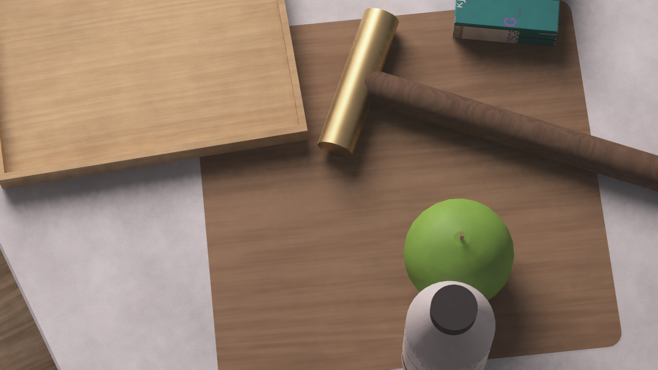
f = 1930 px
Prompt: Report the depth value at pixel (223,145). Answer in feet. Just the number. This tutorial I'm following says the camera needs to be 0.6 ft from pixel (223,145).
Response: 4.6

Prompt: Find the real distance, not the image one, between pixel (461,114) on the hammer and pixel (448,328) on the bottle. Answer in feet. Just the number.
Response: 0.7

